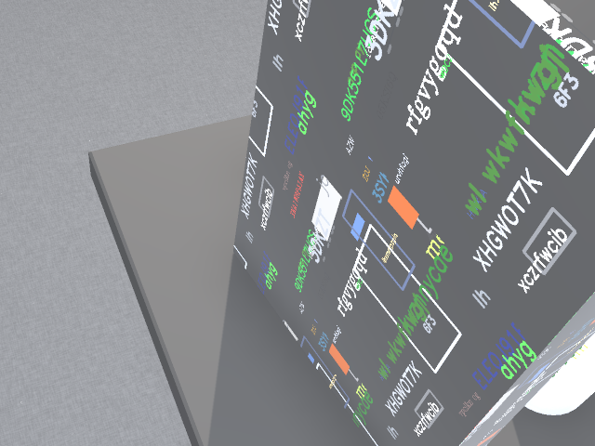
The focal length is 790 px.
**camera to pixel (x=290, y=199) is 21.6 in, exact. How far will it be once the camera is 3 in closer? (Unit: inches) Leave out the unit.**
18.6

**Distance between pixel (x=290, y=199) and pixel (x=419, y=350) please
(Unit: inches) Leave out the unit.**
5.5

